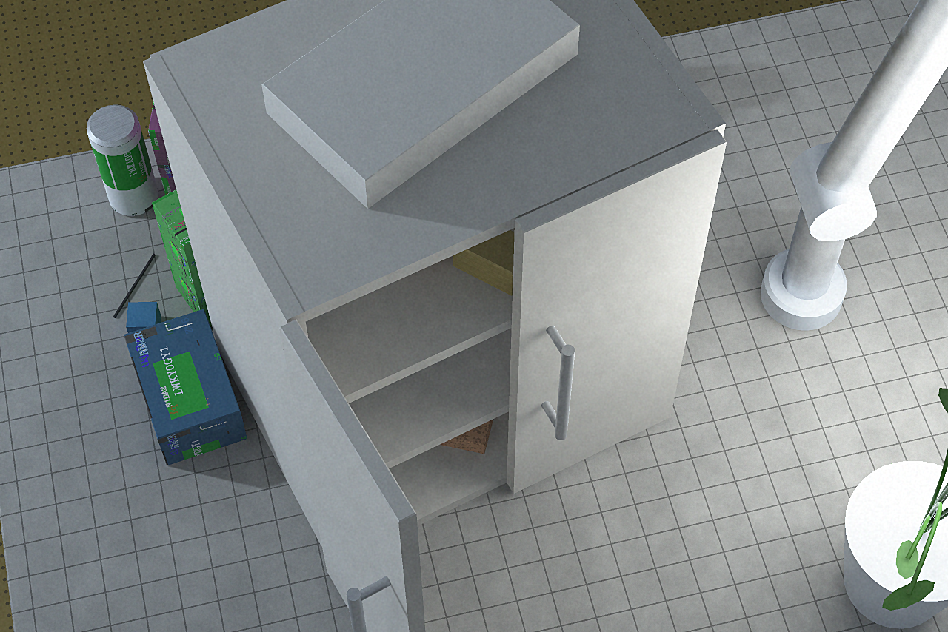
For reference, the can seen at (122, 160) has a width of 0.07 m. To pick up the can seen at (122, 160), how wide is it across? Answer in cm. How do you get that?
Real size = 7.0 cm (your figure)
No estimate is needed, so the answer is 7.0 cm.
